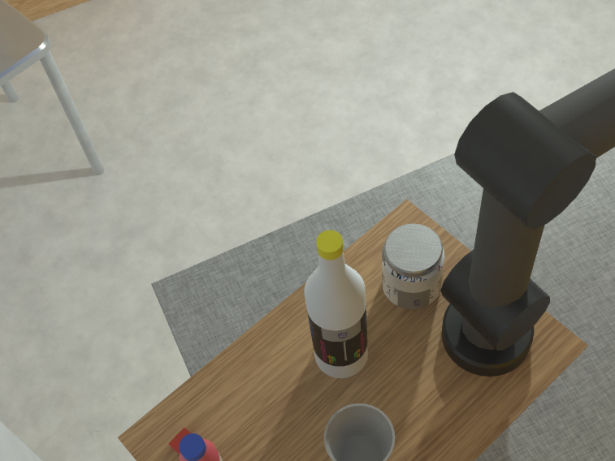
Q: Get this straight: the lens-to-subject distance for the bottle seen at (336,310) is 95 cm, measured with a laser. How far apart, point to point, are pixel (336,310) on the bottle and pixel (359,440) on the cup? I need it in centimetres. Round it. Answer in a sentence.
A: The Euclidean distance from pixel (336,310) on the bottle to pixel (359,440) on the cup measures 20 cm.
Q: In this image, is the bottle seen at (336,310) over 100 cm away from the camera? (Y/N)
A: N
